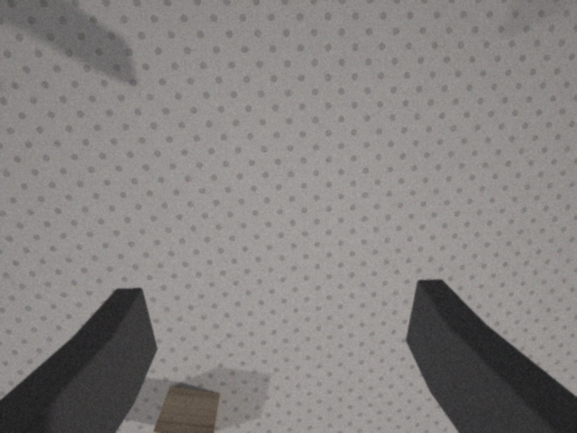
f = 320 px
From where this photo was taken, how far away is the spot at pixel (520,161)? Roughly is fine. The camera is 24 cm from the spot at pixel (520,161).
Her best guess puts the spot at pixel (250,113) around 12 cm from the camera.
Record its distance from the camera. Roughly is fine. Estimated at 22 cm.
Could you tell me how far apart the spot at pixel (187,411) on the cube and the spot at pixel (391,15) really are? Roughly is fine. They're about 32 cm apart.
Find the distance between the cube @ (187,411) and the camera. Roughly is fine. Its depth is about 25 cm.
